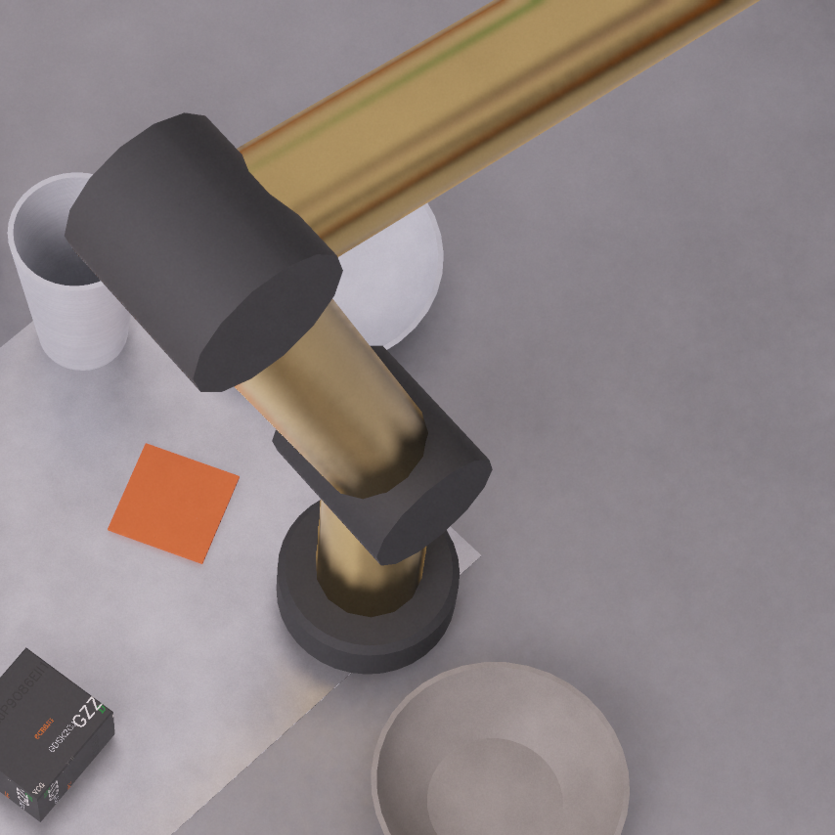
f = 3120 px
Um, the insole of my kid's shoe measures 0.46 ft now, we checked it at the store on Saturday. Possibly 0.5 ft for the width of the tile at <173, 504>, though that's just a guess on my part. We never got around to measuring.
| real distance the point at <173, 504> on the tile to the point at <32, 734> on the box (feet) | 0.5 |
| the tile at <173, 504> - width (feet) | 0.2 |
